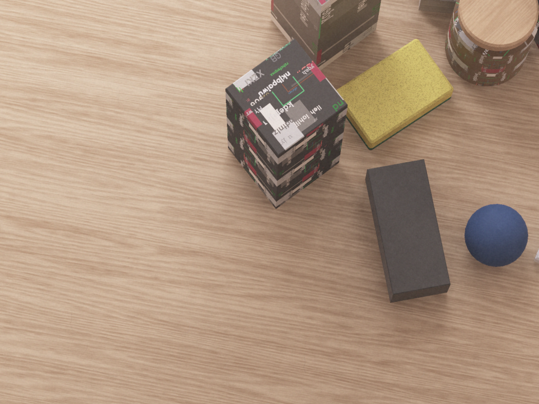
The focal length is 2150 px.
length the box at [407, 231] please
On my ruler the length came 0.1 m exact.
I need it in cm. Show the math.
Real size = 10.0 cm (from the question)
Answer: 10.0 cm
